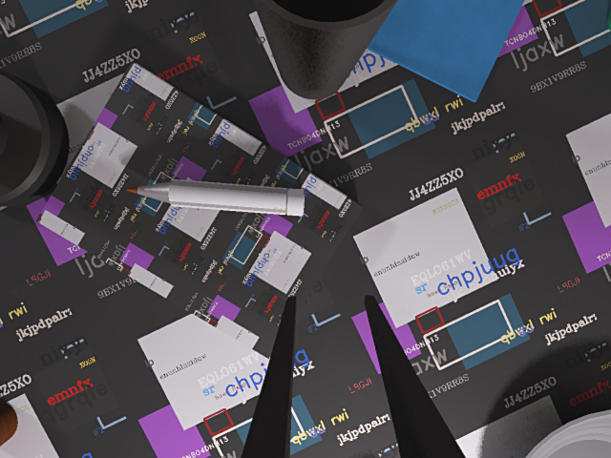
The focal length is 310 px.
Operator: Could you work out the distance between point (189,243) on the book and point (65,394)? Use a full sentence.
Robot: A string stretched from point (189,243) on the book to point (65,394) would measure 14.8 centimetres.
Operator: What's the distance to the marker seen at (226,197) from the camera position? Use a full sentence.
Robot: The distance between the lens and the marker seen at (226,197) is 19.1 centimetres.
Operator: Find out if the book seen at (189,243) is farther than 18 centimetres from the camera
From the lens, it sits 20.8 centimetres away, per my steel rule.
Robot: yep
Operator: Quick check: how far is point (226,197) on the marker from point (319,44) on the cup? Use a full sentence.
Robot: Measured in 3D, the distance from point (226,197) on the marker to point (319,44) on the cup is 9.9 centimetres.
